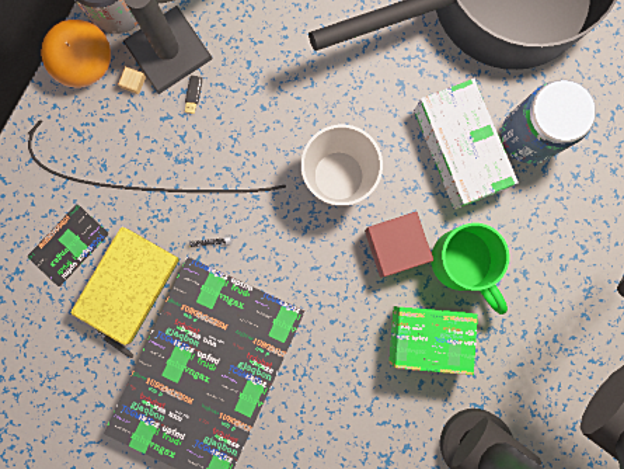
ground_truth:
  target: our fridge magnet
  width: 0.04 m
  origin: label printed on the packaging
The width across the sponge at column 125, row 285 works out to 0.08 m.
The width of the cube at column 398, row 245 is 0.06 m.
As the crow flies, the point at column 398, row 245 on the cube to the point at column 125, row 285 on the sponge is 0.31 m.
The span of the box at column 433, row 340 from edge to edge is 0.06 m.
